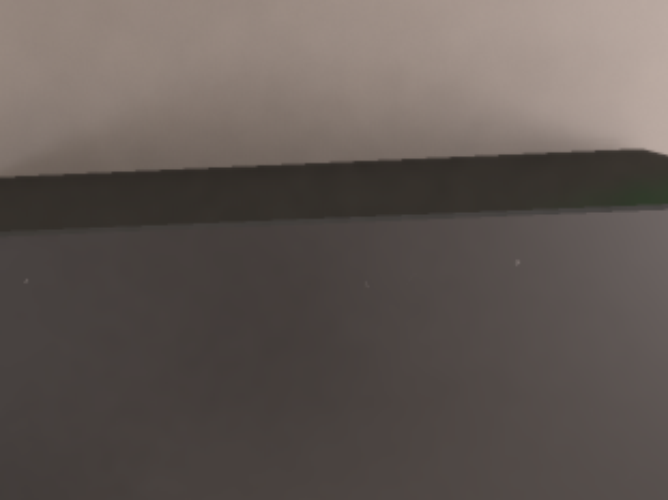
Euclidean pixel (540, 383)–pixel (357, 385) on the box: 3.3 cm.
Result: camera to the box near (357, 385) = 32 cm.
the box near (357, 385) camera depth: 32 cm.
